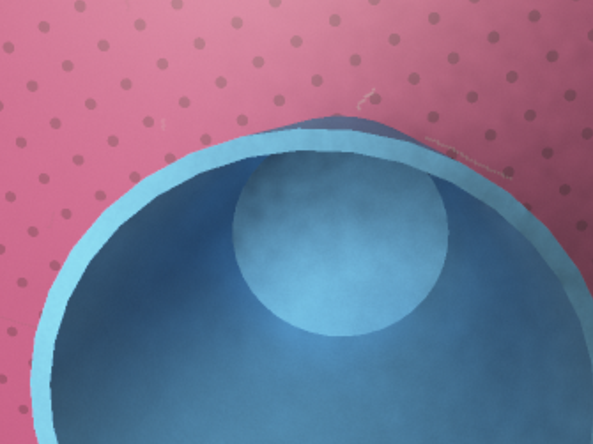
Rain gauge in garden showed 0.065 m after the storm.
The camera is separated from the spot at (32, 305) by 0.23 m.
